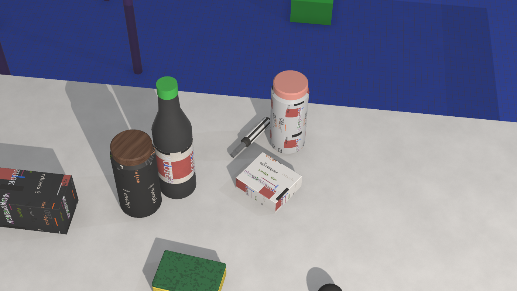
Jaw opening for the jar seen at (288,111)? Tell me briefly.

The jar seen at (288,111): about 5.8 centimetres.

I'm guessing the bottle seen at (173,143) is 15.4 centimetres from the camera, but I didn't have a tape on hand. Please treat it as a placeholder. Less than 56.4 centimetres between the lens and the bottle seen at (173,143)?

no

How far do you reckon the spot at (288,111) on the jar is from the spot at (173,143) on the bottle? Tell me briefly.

About 19.8 centimetres apart.

